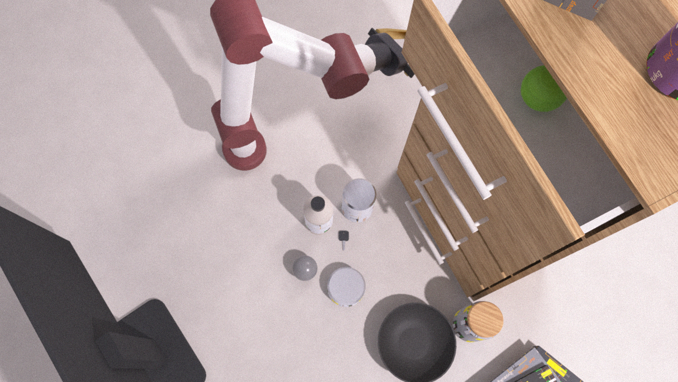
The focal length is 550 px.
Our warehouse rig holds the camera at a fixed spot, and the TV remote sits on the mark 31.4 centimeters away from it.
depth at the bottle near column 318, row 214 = 117.5 centimeters
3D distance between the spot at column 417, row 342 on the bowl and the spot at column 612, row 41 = 78.9 centimeters
